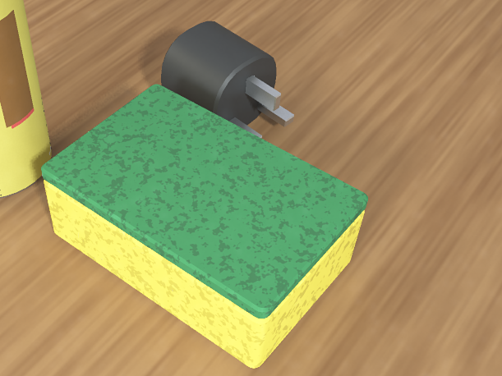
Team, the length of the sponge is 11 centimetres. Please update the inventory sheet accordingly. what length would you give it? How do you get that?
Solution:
Actual size = 11.0 cm (as stated)
No estimate is needed, so the answer is 11.0 cm.
